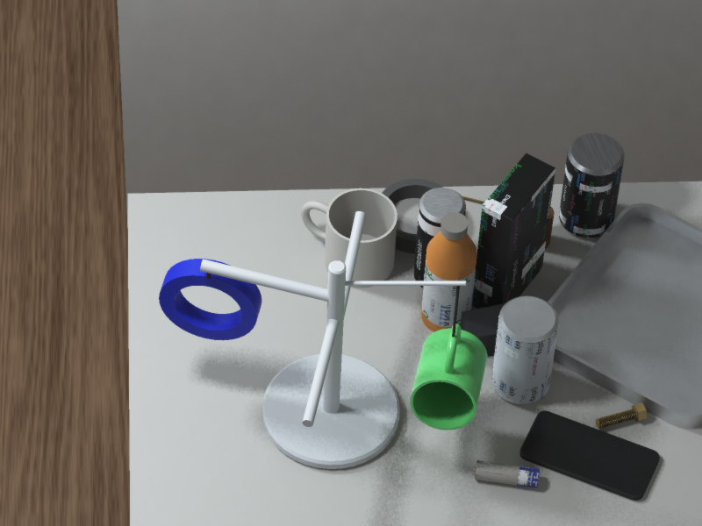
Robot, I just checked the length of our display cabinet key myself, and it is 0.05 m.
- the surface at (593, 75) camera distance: 3.64 m
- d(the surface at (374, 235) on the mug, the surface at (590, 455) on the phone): 0.39 m
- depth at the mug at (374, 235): 3.31 m
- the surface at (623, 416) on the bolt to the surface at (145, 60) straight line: 0.83 m
